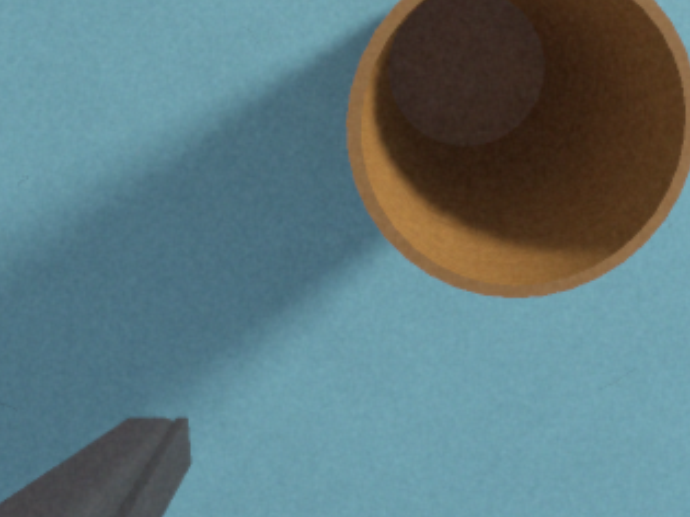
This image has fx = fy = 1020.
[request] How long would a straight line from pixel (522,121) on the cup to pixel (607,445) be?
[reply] 12 centimeters.
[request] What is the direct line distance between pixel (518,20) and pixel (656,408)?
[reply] 14.3 centimeters.
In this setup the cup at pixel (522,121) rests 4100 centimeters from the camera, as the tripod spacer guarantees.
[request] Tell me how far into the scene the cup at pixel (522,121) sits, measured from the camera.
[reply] It looks closer to 30.6 centimeters, so I'd double-check that 4100 centimeters.
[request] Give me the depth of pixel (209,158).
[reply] 31.3 centimeters.
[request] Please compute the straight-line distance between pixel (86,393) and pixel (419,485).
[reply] 11.2 centimeters.
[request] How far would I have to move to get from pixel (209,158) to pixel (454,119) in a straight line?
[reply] 7.5 centimeters.
